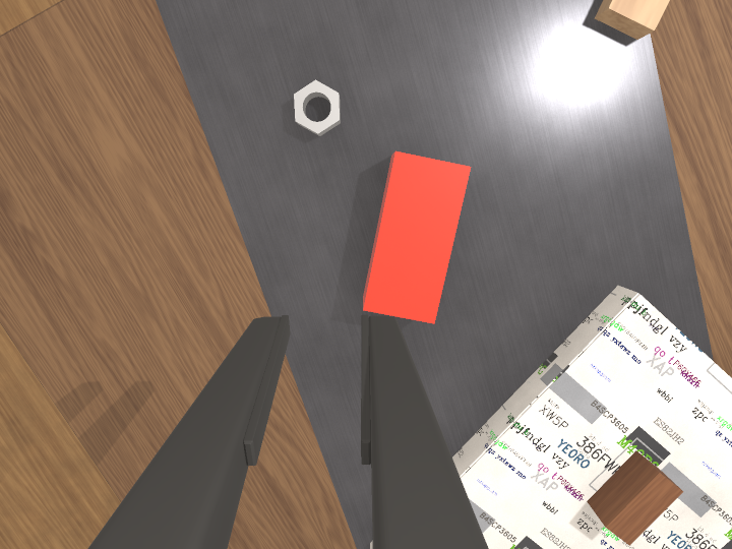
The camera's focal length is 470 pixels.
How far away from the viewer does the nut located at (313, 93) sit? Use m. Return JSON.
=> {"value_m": 0.269}
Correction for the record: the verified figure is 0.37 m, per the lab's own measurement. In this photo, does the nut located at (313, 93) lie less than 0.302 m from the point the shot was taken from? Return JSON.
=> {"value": false}
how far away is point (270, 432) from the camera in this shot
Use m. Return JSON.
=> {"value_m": 0.44}
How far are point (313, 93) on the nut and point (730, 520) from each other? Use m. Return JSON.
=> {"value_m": 0.523}
